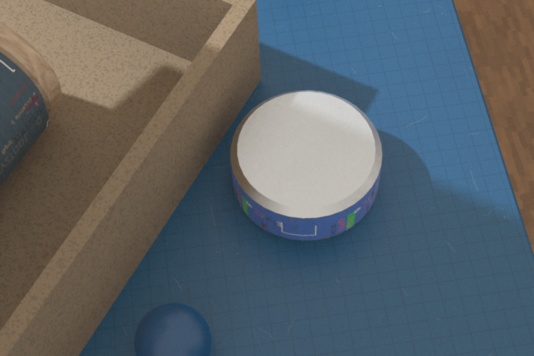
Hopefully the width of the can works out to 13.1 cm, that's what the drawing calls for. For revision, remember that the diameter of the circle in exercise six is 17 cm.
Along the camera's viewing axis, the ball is 46.8 cm out.
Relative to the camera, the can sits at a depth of 52.1 cm.
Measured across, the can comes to 8.3 cm.
